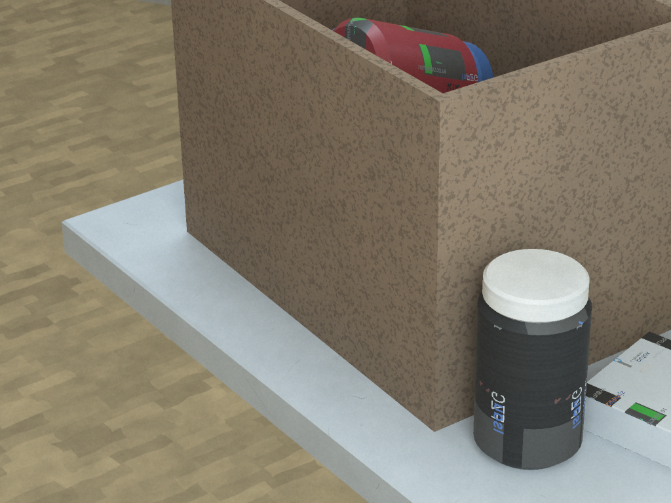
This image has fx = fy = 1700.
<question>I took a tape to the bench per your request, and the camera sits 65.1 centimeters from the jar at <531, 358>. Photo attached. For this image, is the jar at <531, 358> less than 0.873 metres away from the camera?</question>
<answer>yes</answer>
